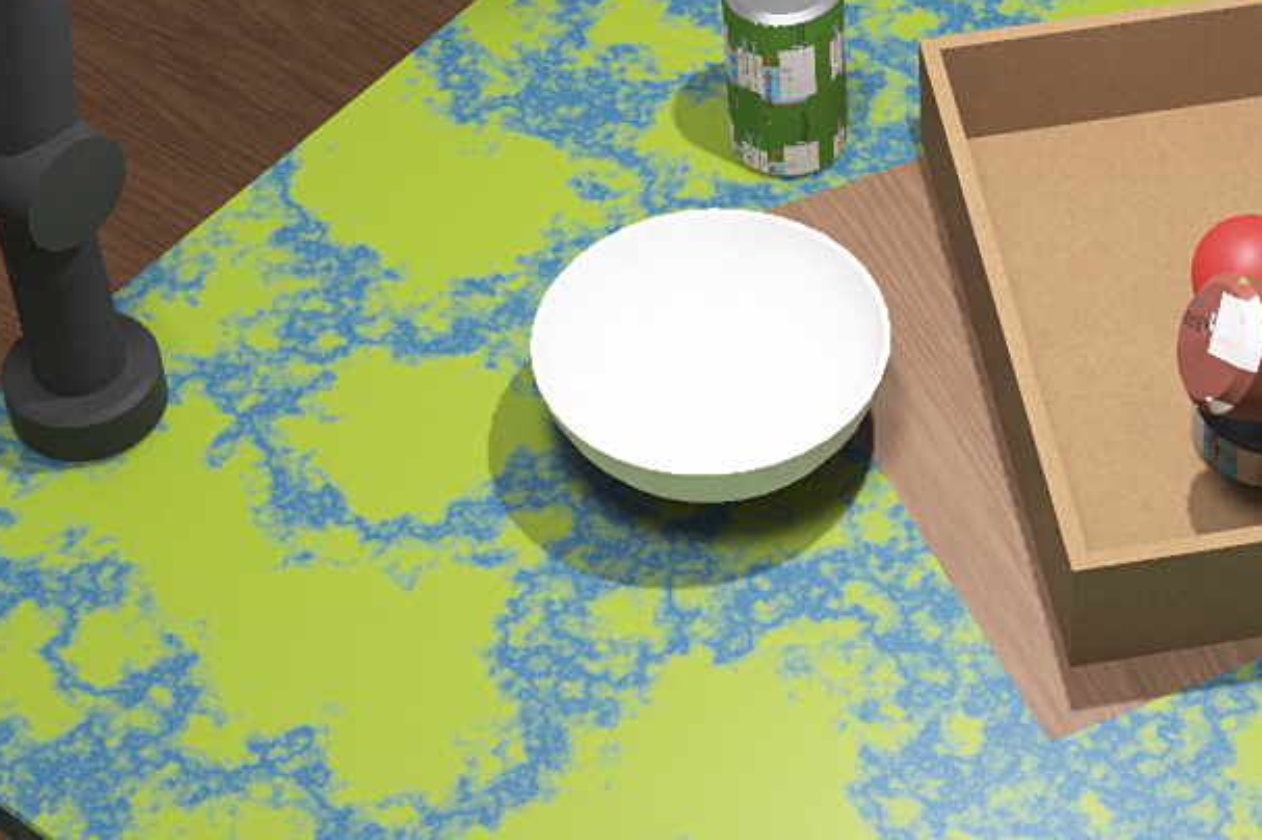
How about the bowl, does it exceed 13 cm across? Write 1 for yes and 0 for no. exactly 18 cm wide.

1

